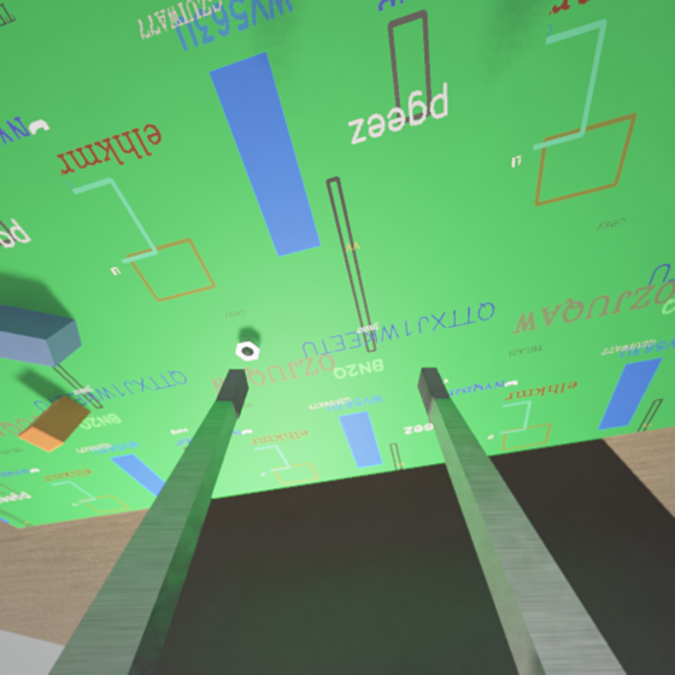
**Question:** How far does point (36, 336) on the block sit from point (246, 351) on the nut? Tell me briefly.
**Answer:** approx 15.8 centimetres

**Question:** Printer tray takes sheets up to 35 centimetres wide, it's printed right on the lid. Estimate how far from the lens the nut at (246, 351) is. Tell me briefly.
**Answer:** Somewhere near 27 centimetres.

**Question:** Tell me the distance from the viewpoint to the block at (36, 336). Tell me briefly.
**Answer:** The depth is 22.5 centimetres.

